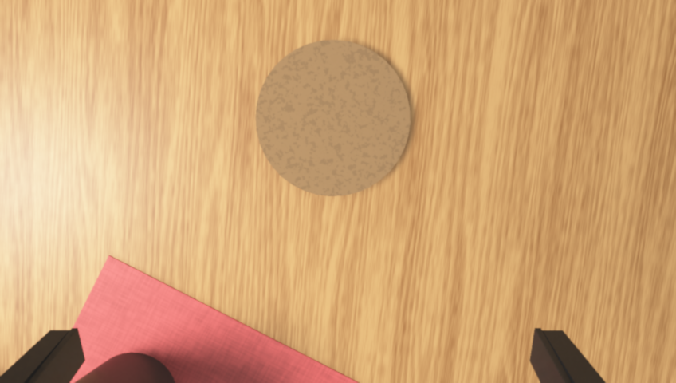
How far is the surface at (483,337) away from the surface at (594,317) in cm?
About 7.6cm.
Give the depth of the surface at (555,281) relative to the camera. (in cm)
About 34.3cm.
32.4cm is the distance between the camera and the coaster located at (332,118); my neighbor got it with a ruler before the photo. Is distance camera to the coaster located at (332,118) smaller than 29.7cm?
No.
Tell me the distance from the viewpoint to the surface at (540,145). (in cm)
About 33.1cm.
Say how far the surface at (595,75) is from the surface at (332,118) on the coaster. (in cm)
About 16.9cm.
